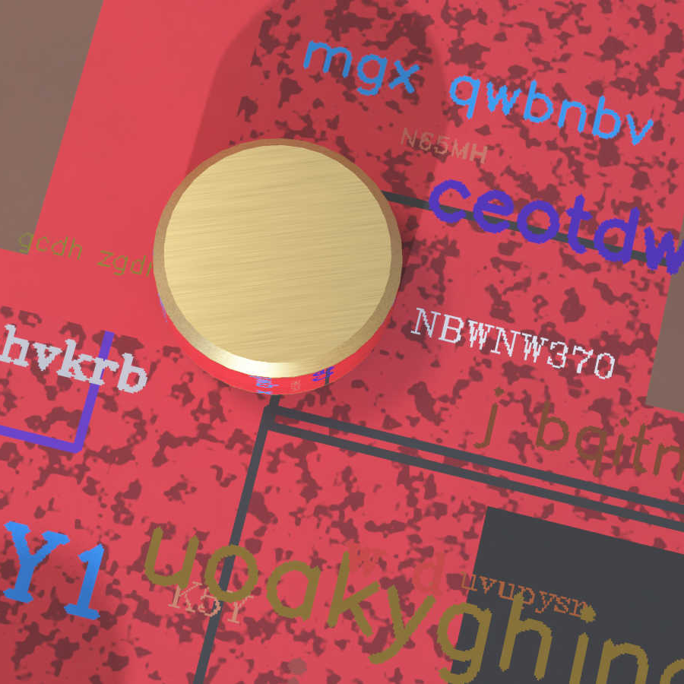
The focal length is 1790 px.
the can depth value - 60.5 centimetres
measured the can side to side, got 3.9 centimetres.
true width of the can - 3.9 centimetres
